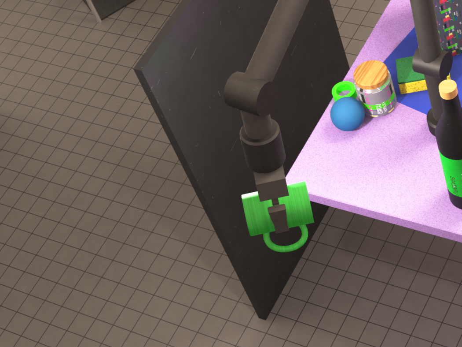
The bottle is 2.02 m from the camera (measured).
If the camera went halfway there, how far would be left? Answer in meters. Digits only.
1.01
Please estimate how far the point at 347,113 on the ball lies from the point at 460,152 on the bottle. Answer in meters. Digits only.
0.34
